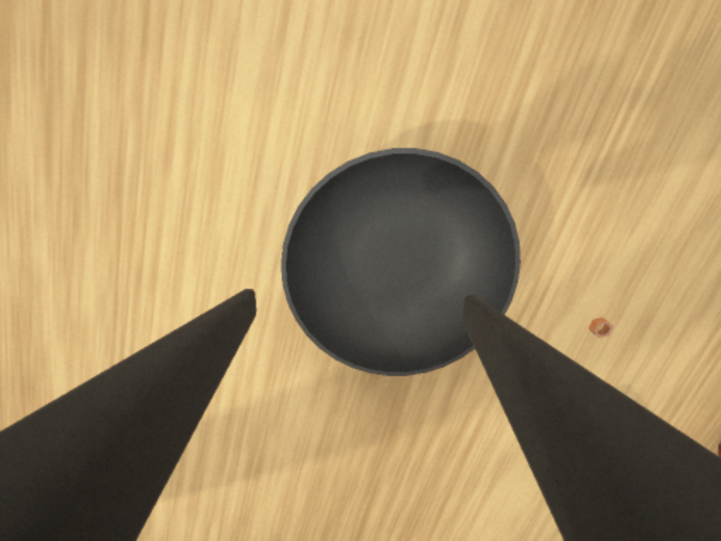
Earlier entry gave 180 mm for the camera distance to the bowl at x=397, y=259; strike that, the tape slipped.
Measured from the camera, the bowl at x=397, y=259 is 258 mm away.
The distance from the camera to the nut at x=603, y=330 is 278 mm.
